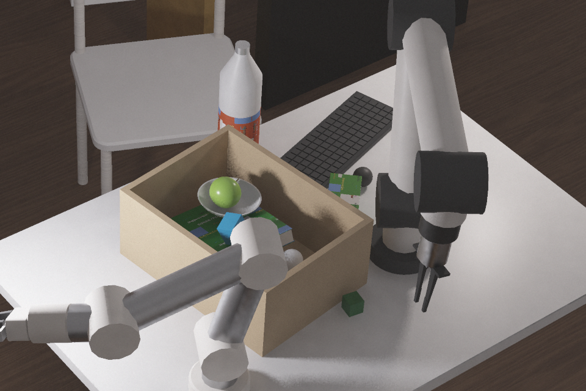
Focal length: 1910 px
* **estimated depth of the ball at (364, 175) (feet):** 13.2
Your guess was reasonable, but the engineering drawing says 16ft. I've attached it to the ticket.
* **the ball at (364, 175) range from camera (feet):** 16
